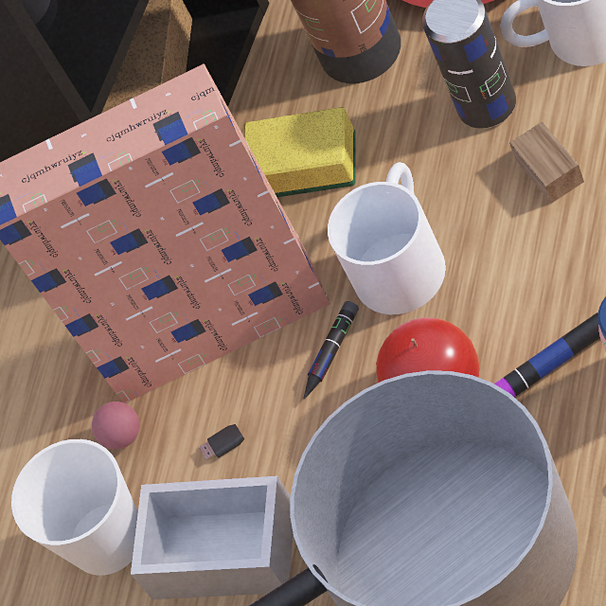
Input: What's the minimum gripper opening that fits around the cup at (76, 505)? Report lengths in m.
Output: Measured across, the cup at (76, 505) comes to 0.1 m.
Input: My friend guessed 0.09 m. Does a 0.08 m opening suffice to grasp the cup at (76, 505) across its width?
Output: no
